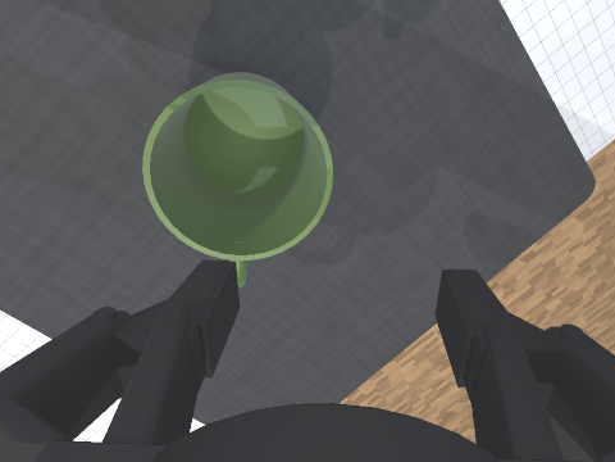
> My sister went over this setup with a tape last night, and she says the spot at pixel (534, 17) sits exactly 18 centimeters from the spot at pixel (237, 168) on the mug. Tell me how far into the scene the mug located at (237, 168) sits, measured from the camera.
Depth: 21.6 centimeters.
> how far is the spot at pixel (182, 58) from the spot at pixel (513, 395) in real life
I get 19.8 centimeters.
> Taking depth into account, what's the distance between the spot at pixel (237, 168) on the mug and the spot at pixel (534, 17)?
Based on your figure, 18 centimeters.
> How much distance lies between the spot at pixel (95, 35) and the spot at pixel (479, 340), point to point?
I get 20.5 centimeters.
